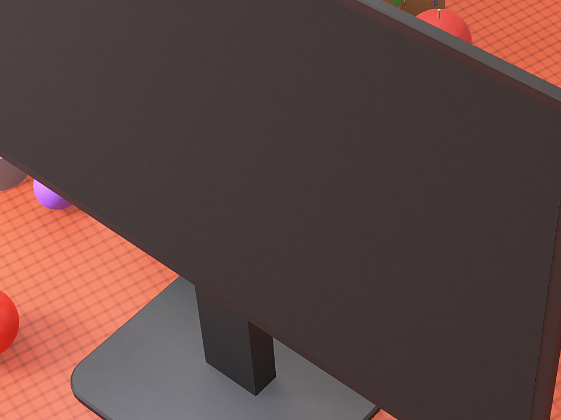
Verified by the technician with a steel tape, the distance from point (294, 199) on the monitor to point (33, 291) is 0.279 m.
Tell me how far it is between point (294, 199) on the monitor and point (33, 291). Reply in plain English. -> Point (294, 199) on the monitor and point (33, 291) are 0.279 m apart.
